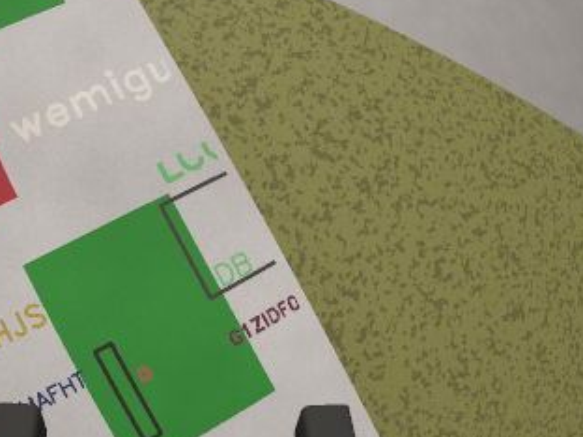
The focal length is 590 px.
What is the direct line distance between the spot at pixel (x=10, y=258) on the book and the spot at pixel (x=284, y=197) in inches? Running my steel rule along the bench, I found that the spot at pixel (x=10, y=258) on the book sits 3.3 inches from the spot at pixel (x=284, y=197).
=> 3.3
